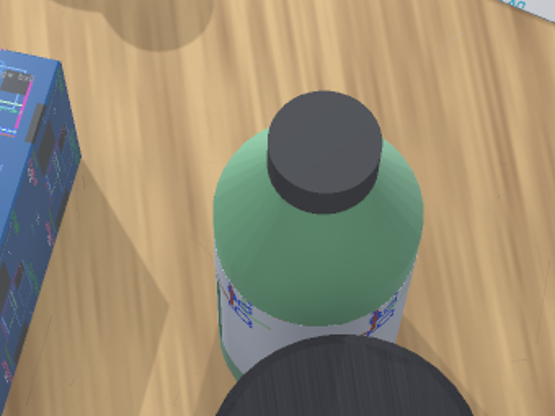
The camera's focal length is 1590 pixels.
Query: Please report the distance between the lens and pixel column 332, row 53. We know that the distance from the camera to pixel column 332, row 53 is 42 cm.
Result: 42 cm.
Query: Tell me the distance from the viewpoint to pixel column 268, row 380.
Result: Around 29.9 cm.
